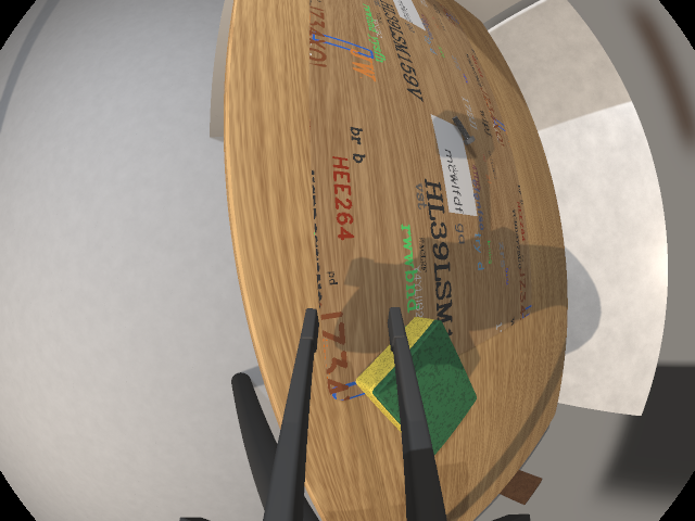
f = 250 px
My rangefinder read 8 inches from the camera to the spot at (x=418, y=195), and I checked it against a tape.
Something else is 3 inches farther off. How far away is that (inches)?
11 inches
